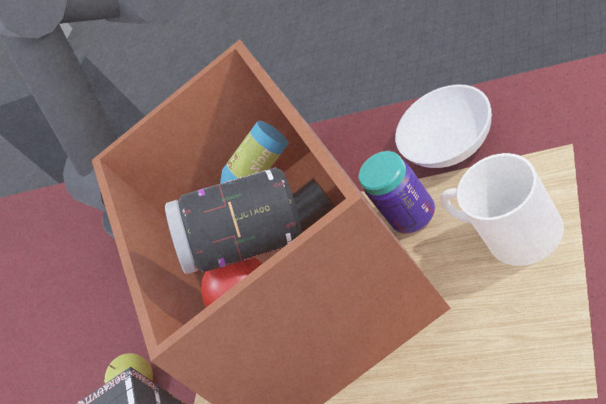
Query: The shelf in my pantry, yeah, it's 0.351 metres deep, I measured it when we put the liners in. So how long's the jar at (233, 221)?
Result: 0.132 metres
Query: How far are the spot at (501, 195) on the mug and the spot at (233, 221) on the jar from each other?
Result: 0.317 metres
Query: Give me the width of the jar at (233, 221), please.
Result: 0.083 metres
